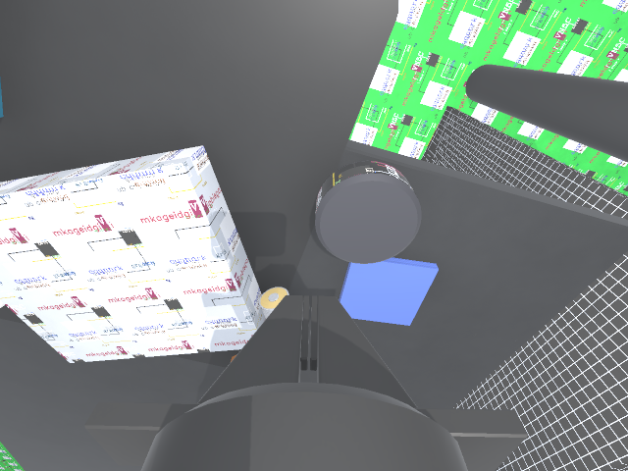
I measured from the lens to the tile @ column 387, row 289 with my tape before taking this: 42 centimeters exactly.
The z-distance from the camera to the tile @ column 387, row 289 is 42 centimeters.
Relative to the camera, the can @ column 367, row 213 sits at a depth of 30.7 centimeters.
